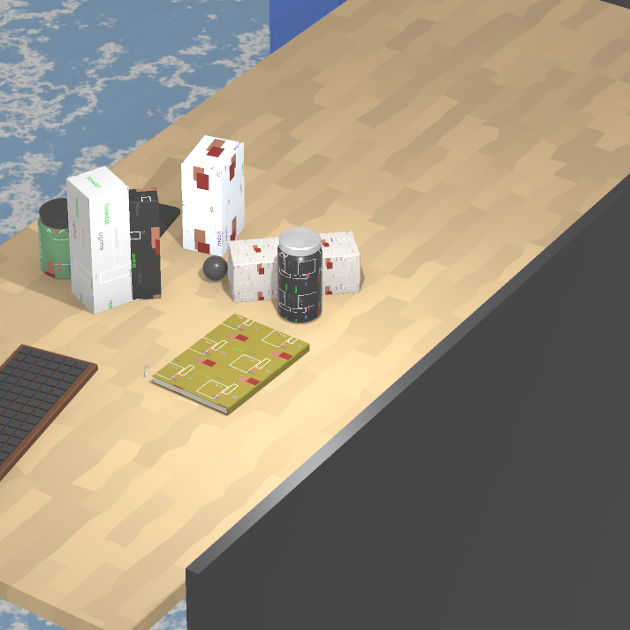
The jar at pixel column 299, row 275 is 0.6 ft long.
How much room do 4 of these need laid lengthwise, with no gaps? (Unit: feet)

2.4 ft

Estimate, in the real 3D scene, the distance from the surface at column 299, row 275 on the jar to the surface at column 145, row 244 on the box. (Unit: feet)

1 ft

